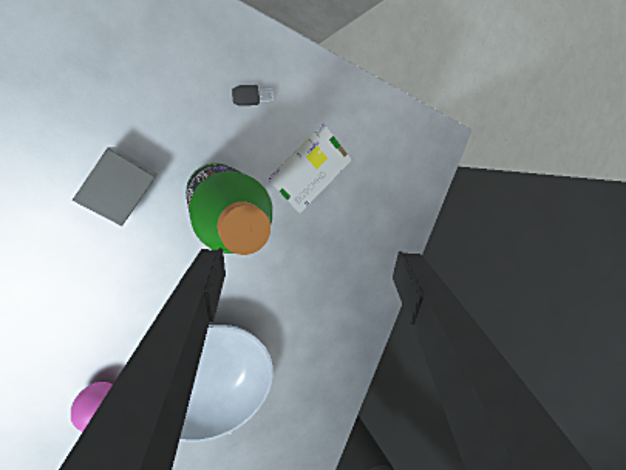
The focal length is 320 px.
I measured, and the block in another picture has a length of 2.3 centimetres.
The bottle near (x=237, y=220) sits 18.4 centimetres from the camera.
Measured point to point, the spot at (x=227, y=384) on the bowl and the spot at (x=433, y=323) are 33.1 centimetres apart.
